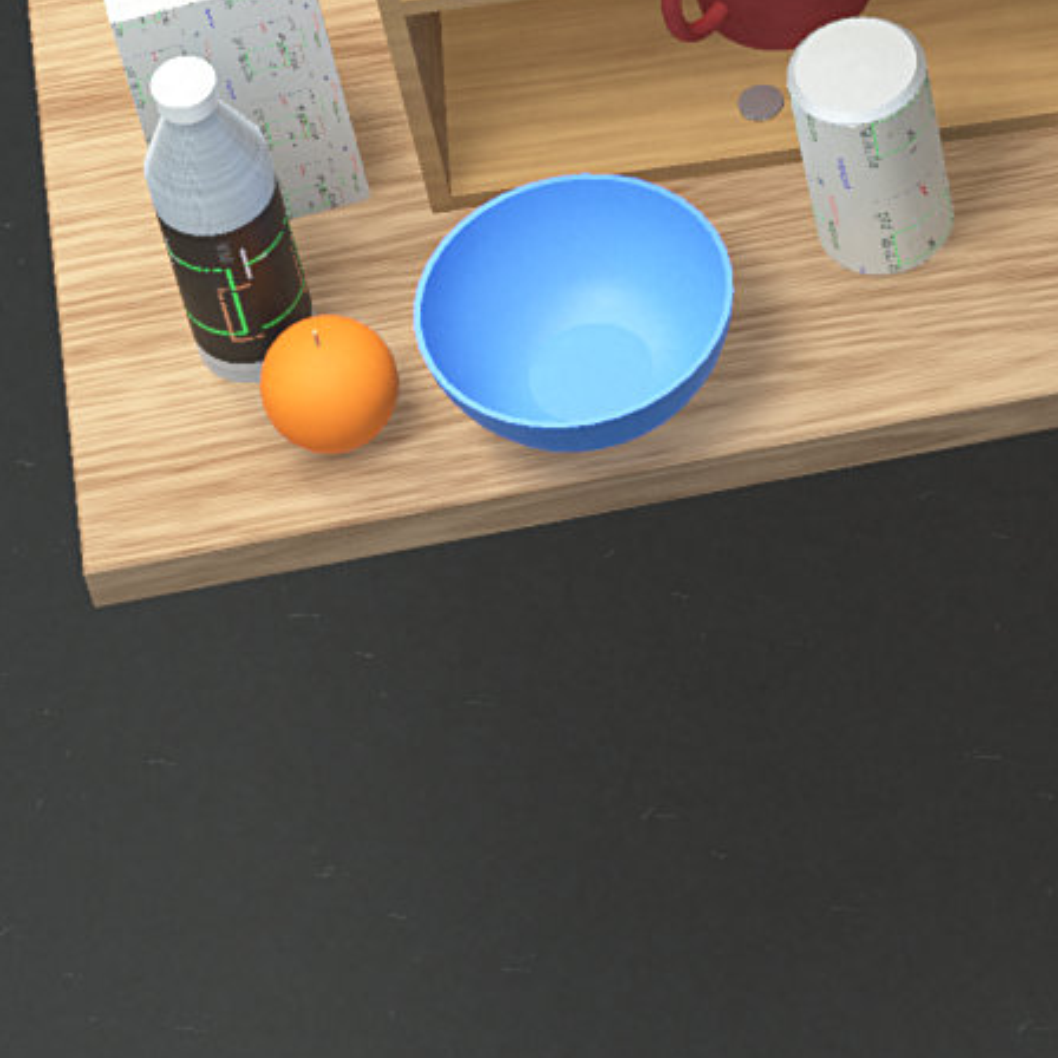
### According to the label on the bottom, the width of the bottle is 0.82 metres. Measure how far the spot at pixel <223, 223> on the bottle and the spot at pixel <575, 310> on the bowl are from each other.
About 0.19 metres

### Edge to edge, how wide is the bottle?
0.82 metres can't be right. It looks like about 0.06 metres.

